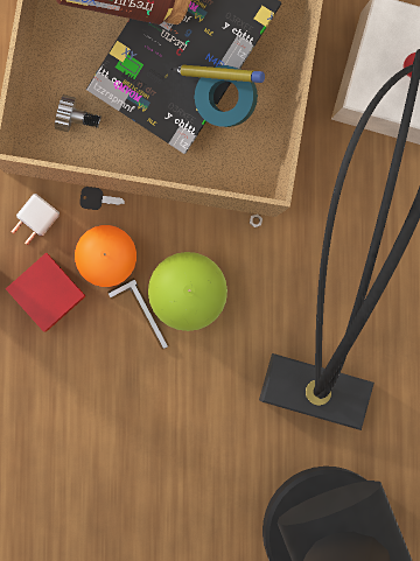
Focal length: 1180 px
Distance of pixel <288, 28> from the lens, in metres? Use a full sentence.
The camera is separated from pixel <288, 28> by 1.29 metres.
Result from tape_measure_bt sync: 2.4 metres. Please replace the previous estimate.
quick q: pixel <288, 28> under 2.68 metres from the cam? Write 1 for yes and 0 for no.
1
